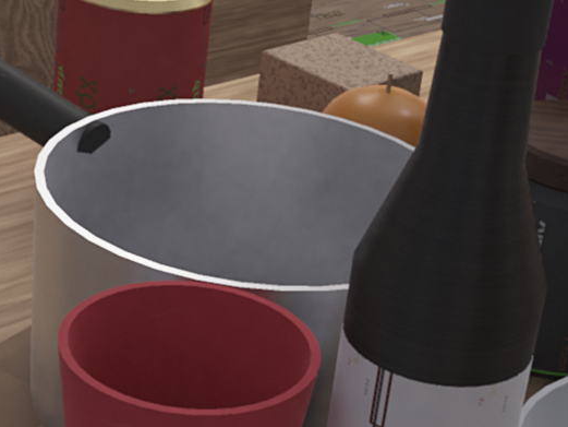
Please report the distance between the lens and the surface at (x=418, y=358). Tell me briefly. Around 48.6cm.
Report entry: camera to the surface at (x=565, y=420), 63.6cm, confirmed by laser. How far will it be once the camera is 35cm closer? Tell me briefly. It works out to 28.6cm.
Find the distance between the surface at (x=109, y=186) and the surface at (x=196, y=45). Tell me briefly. It comes to 12.7cm.
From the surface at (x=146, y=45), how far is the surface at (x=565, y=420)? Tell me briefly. Straight line: 28.3cm.
